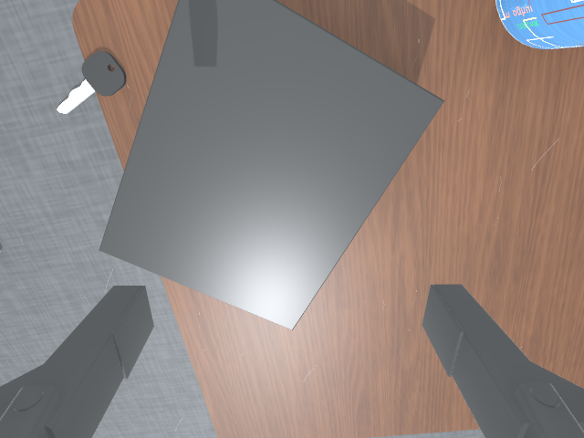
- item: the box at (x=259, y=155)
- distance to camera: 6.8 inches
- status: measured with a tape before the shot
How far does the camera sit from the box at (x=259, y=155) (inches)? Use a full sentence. The camera is separated from the box at (x=259, y=155) by 6.8 inches.
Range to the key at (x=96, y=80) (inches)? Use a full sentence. The camera sees the key at (x=96, y=80) at a depth of 7.9 inches.
